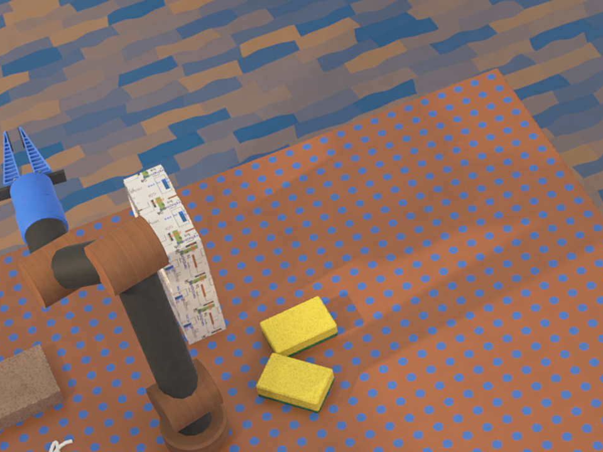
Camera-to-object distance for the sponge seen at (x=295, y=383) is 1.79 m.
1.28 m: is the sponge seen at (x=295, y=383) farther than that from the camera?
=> yes
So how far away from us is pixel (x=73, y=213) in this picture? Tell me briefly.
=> The camera is separated from pixel (x=73, y=213) by 2.91 m.
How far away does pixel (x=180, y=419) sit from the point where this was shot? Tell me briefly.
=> Seen from the camera, pixel (x=180, y=419) lies at a depth of 1.7 m.
